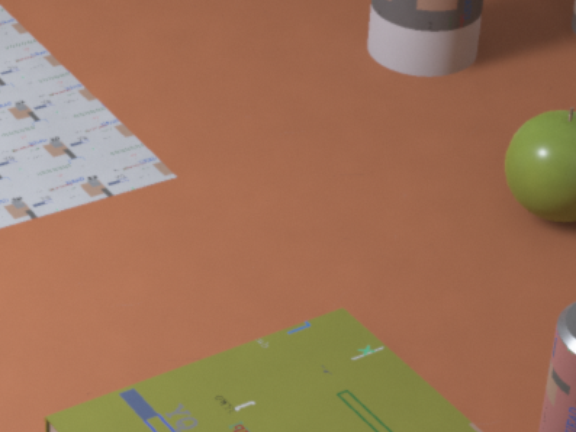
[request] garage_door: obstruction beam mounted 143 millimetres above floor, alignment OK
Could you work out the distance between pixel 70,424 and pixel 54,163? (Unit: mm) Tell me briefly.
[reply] They're about 315 millimetres apart.
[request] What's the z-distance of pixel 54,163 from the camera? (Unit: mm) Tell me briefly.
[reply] I'd say 1402 millimetres.
